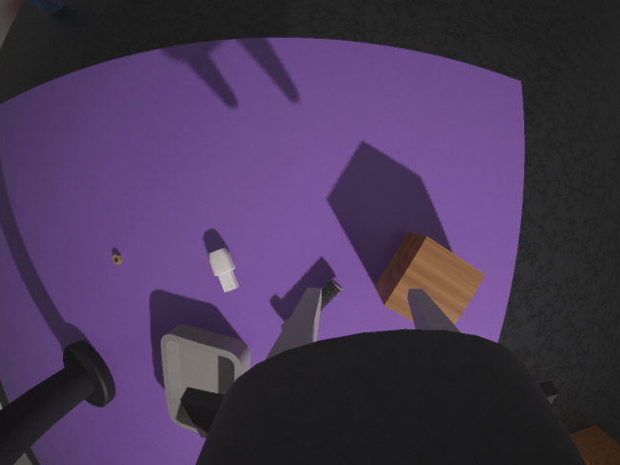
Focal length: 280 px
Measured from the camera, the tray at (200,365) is 24 cm away.
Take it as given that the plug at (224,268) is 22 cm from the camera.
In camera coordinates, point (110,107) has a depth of 24.3 cm.
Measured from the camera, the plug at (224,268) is 22 cm away.
